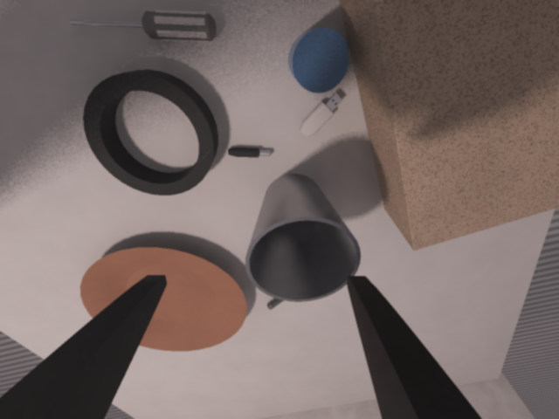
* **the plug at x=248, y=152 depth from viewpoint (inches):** 9.2
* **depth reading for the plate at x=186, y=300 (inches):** 13.6
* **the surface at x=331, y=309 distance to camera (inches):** 14.6
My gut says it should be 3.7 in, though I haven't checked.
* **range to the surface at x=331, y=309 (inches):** 14.6
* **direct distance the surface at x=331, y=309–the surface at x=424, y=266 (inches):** 5.4
